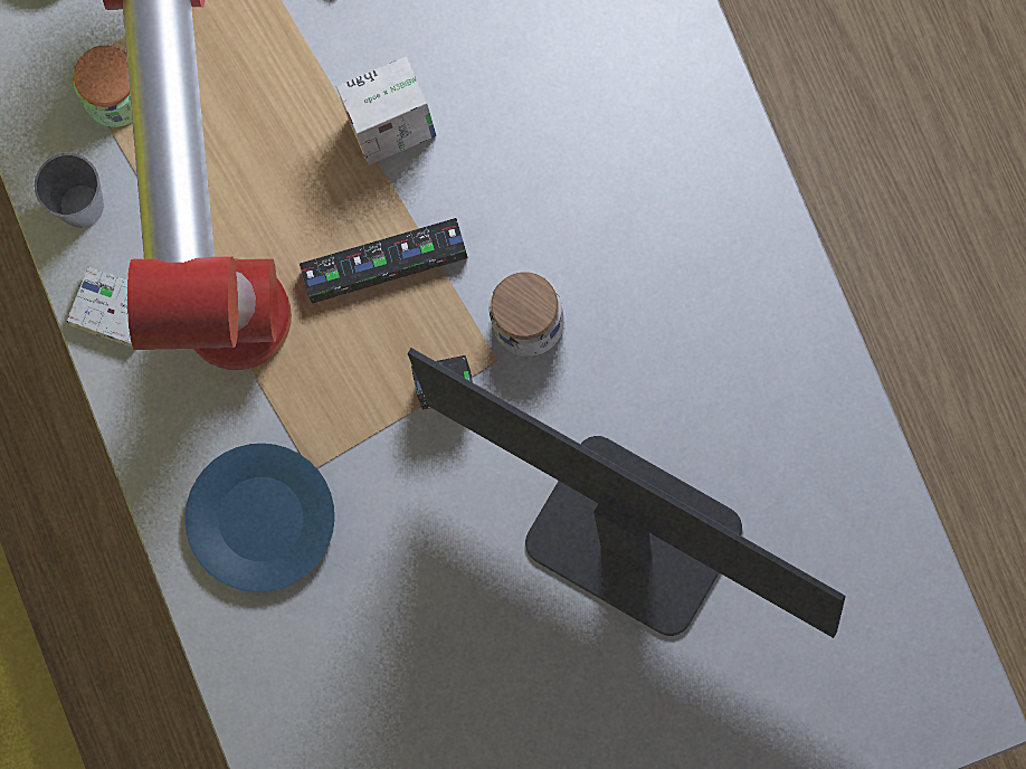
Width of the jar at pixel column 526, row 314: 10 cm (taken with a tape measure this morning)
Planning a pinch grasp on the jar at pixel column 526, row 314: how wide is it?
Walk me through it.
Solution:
True size: about 10.0 cm (as stated)
No estimate is needed, so the answer is 10.0 cm.
